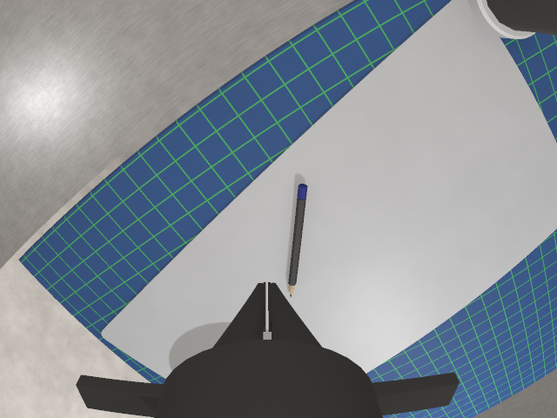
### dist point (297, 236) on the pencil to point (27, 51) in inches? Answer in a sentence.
In the real scene, point (297, 236) on the pencil and point (27, 51) are separated by 46.9 inches, point to point.

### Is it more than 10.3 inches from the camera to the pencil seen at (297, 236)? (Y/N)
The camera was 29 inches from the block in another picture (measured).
Y

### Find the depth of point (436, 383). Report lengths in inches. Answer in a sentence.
The z-distance from the camera to point (436, 383) is 4.2 inches.

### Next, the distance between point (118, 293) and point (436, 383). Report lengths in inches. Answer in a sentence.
Going straight from point (118, 293) to point (436, 383) covers 15.8 inches.

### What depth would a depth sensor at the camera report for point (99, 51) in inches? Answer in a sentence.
The z-distance from the camera to point (99, 51) is 39.3 inches.

